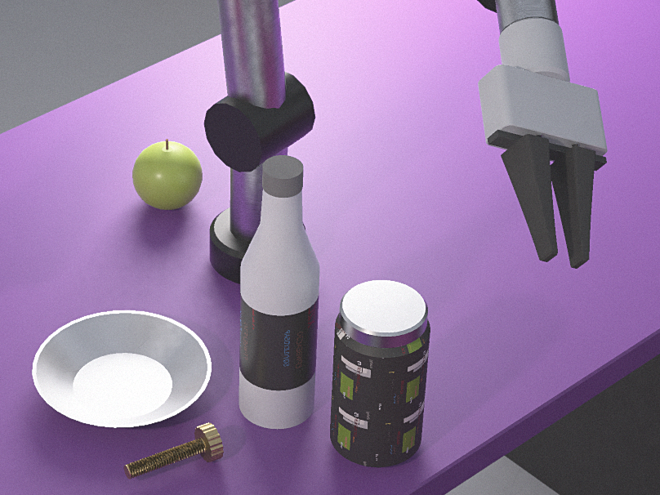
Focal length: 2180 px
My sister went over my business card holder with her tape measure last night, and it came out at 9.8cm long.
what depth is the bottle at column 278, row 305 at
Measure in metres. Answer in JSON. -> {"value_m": 1.64}
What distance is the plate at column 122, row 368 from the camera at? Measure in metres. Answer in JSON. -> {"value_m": 1.76}
